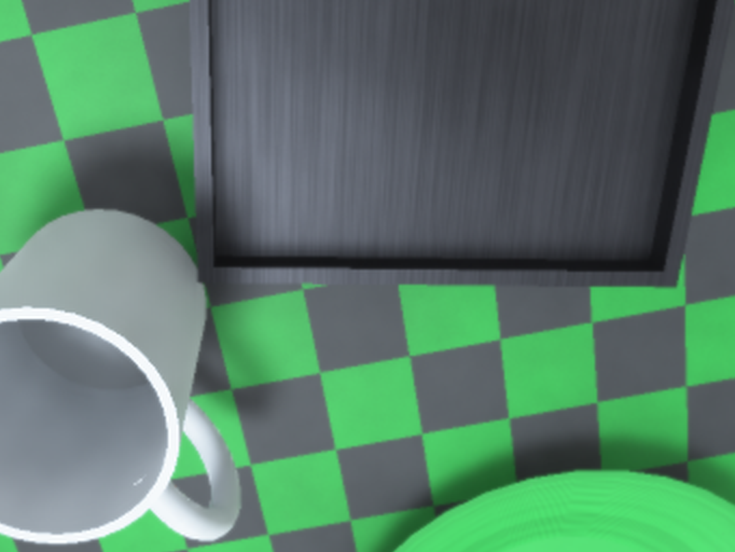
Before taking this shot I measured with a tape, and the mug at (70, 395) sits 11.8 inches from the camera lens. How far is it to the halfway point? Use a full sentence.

Going by the figure you gave, it's 5.9 inches.

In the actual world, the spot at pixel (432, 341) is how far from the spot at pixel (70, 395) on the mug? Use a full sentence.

The vector from the spot at pixel (70, 395) on the mug to the spot at pixel (432, 341) has a length of 5.3 inches.

